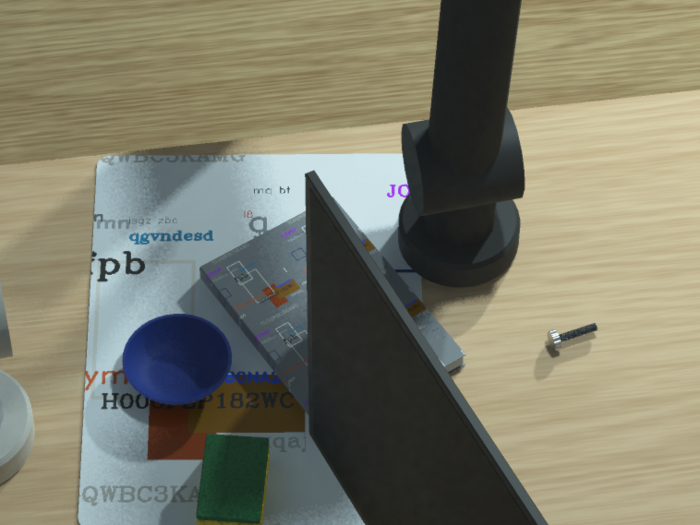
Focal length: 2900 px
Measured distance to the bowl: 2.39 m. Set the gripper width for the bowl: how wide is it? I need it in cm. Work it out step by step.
Distance = 239.0 cm (from the question)
Opposite edges: (122, 359), (231, 359)
Size in the image = 231 - 122 = 109 px
True size = distance * size in the image / focal length = 239.0 * 109 / 2900 = 9.0 cm
